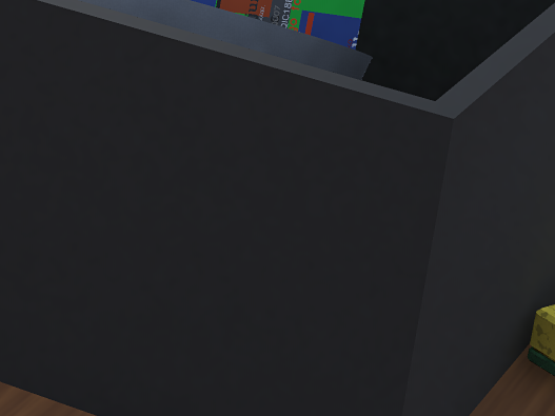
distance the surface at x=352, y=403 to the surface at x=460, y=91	130 millimeters
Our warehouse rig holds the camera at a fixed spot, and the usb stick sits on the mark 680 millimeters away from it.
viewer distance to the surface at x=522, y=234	1018 millimeters
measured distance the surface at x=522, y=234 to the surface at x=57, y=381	208 millimeters
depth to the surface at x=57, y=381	980 millimeters
